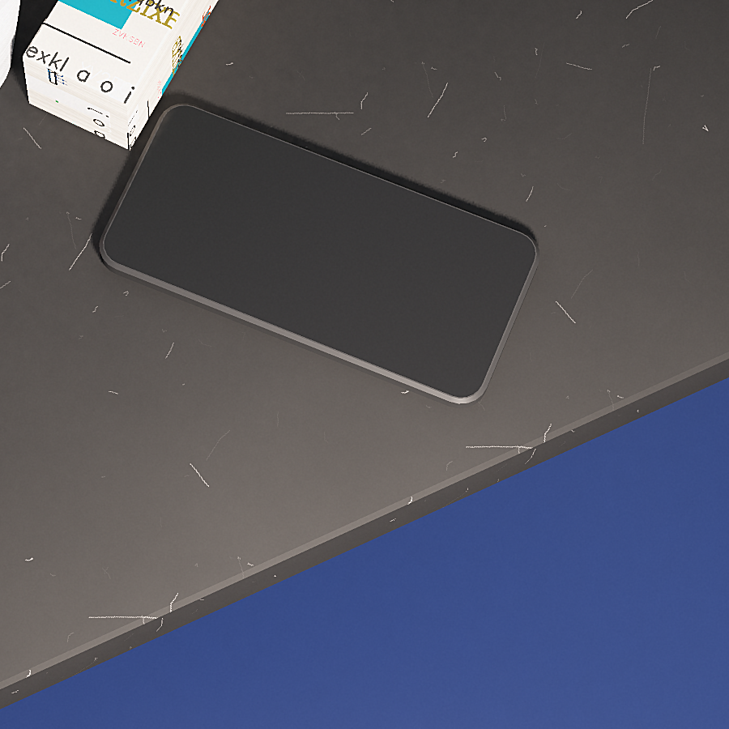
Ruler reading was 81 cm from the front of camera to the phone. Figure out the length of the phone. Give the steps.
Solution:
Depth = 81.0 cm (given)
Edges: (129, 177), (511, 329)
Span in pixels = sqrt((511 - 129)**2 + (329 - 177)**2) = 411 px
Focal length ~ 2530 px
Actual span = depth * span in pixels / focal length = 81.0 * 411 / 2530 = 13.2 cm
